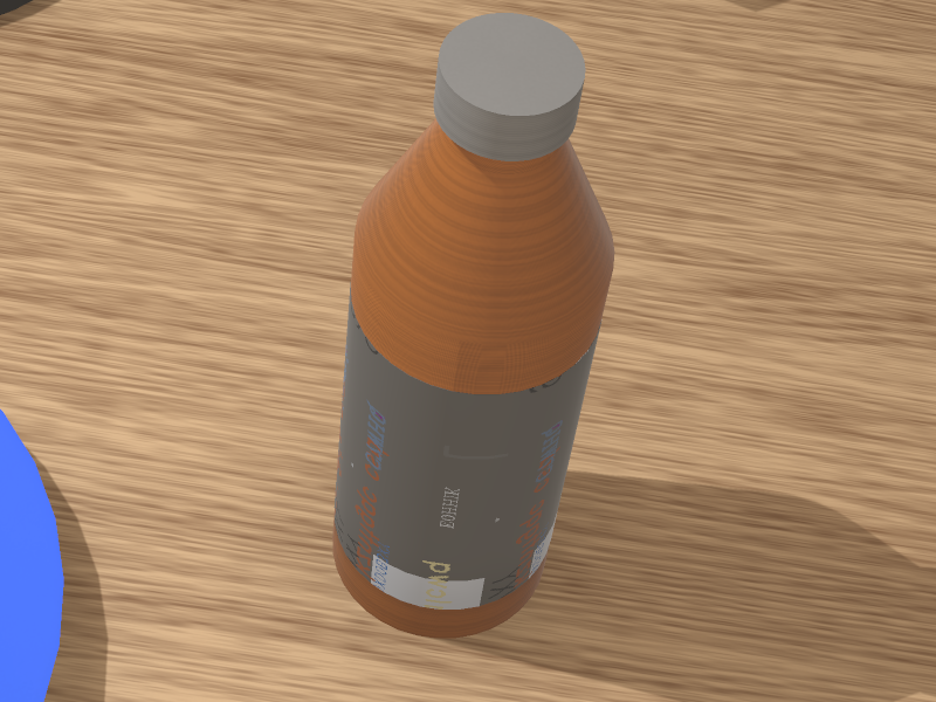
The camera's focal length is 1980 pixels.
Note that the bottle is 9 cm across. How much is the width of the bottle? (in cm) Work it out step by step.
Real size = 9.0 cm (as stated)
So the width is 9.0 cm.
